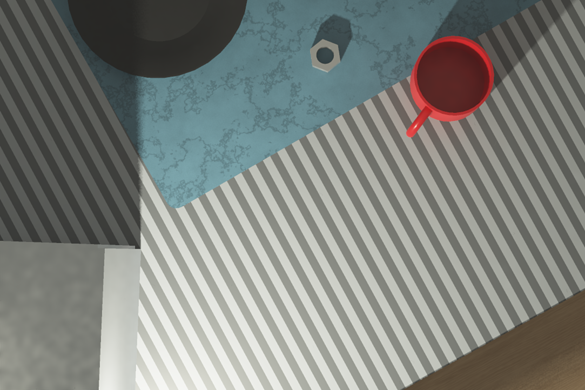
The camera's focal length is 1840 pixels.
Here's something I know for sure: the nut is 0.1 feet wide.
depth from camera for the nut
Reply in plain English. The nut sits 6.6 feet from the camera.
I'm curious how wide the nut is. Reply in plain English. The nut measures 0.1 feet across.
